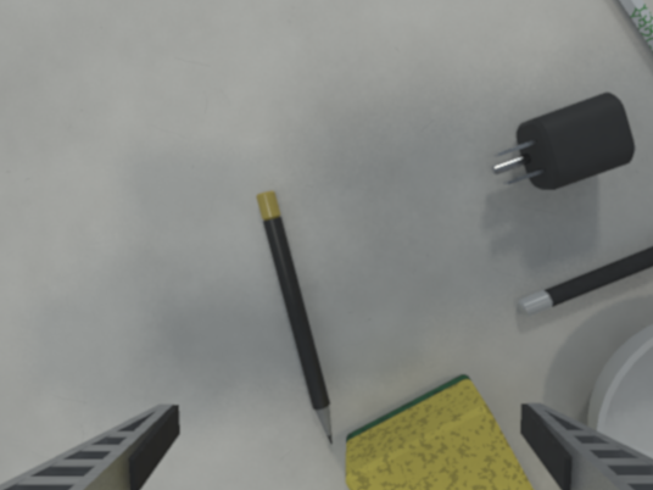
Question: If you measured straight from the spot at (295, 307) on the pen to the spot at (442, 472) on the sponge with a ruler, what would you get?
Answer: About 96 mm.

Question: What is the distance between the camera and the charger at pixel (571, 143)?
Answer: Close to 192 mm.

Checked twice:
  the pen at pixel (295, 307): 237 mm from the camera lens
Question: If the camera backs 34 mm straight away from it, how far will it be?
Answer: Going by the figure you gave, it's 271 mm.

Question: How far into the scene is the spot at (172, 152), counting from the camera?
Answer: It's 241 mm away.

